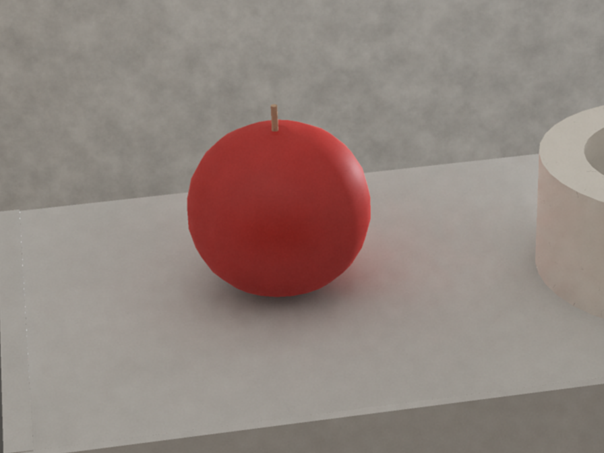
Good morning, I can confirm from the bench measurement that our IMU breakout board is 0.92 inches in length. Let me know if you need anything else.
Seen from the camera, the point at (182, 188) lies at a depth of 126.3 inches.
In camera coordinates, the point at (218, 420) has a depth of 21.8 inches.
